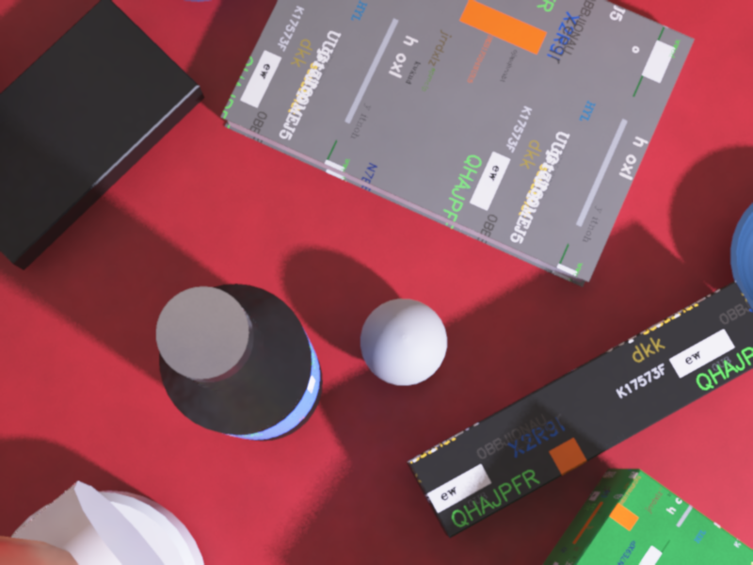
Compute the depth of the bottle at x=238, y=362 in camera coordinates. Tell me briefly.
The z-distance from the camera to the bottle at x=238, y=362 is 0.396 metres.

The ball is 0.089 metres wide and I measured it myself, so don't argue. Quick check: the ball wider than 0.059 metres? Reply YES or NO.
YES

